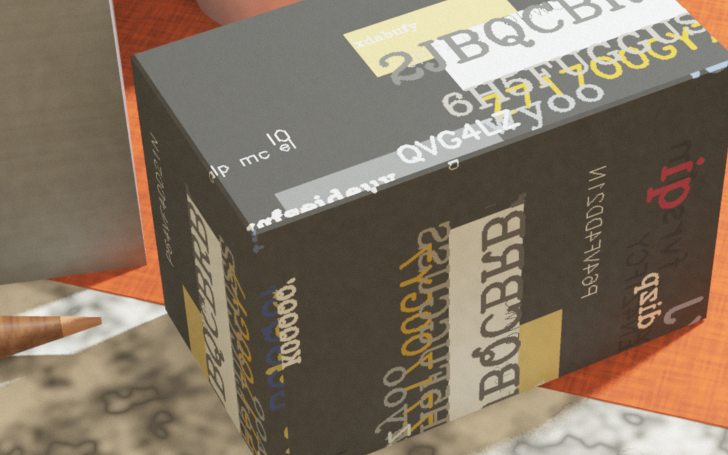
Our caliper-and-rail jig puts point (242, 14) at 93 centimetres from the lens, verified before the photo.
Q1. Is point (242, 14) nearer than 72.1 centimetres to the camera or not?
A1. no

